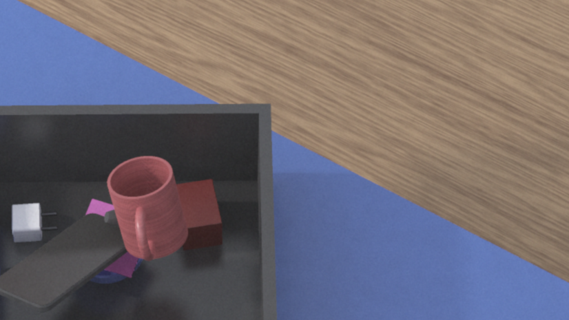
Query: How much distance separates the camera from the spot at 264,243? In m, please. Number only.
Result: 1.73
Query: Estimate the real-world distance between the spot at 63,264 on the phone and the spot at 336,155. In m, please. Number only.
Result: 1.12
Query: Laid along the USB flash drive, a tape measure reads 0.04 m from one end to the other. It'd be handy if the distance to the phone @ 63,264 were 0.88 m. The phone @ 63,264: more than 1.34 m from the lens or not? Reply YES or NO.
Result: YES
